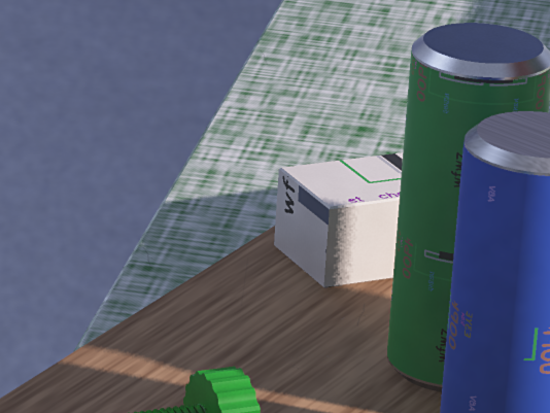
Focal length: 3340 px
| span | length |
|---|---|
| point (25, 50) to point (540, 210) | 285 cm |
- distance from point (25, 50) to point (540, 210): 285 cm
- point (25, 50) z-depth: 414.7 cm
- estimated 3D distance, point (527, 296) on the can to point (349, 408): 15 cm
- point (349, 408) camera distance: 147 cm
